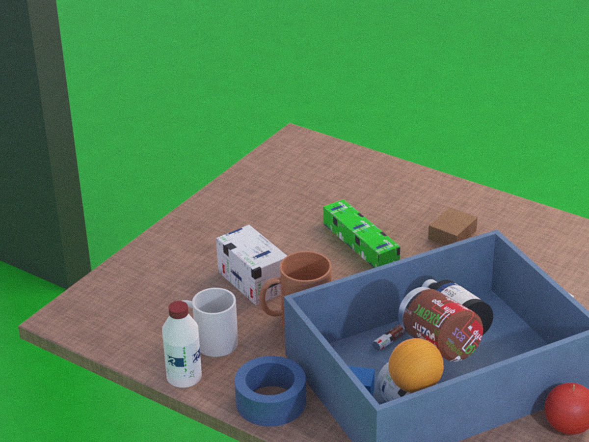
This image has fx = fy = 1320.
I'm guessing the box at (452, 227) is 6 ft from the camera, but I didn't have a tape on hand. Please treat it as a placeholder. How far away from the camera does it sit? Looks like 7.8 ft.
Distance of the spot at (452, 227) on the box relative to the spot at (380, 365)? About 1.2 ft apart.
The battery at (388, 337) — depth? Roughly 7.1 ft from the viewpoint.
